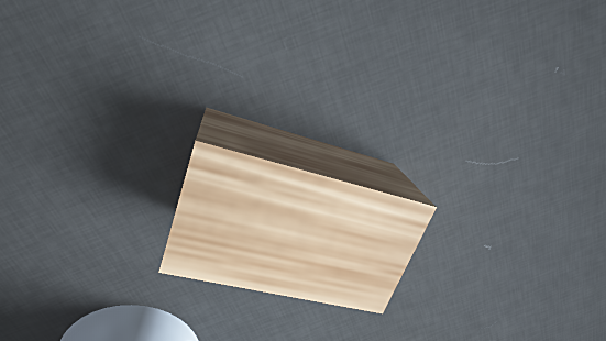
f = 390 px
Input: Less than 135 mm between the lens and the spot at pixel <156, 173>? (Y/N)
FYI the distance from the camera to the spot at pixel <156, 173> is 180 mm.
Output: N
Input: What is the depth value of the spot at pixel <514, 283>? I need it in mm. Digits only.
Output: 241
